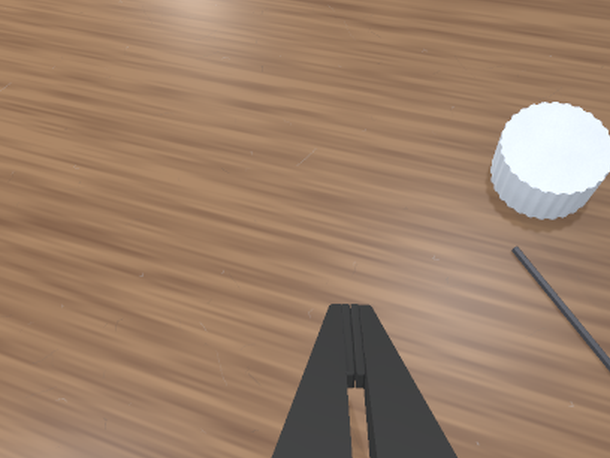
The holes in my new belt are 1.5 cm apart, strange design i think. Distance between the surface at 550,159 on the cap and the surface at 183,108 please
Looks like 17 cm.

